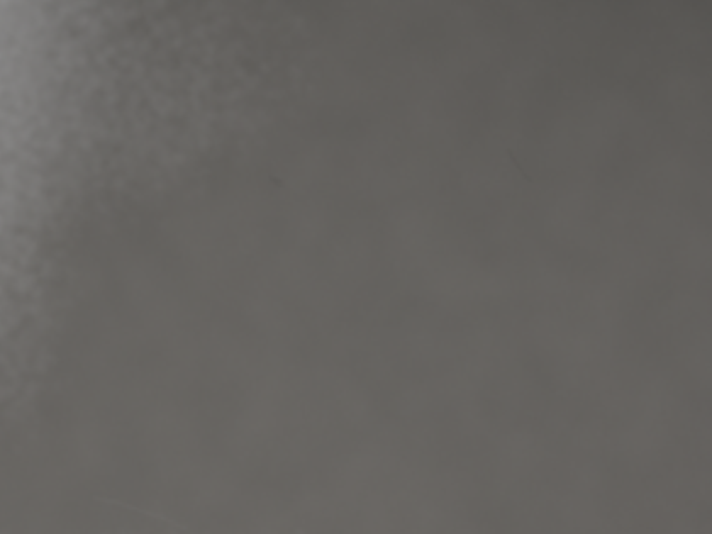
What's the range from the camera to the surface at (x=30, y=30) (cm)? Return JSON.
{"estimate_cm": 14.6}
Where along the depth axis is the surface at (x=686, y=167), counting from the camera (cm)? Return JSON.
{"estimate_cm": 15.8}
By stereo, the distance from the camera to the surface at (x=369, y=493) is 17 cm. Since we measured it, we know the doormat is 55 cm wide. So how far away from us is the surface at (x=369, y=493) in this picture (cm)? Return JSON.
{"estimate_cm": 17}
